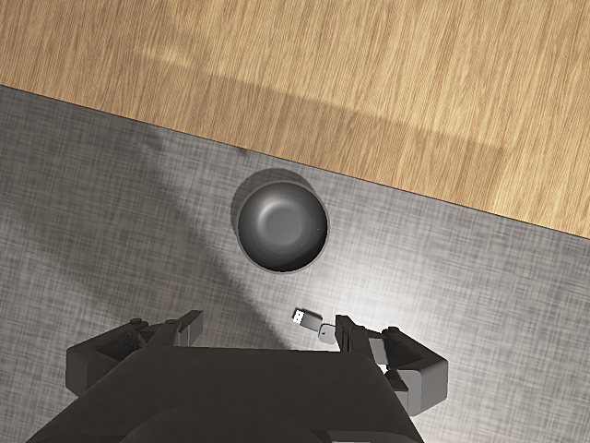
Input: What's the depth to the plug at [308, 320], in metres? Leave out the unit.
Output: 0.358
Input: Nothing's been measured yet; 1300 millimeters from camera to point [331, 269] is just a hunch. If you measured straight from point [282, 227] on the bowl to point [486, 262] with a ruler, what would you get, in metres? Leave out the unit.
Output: 0.252
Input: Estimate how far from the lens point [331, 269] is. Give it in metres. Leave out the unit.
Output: 0.365
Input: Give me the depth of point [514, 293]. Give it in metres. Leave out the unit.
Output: 0.361
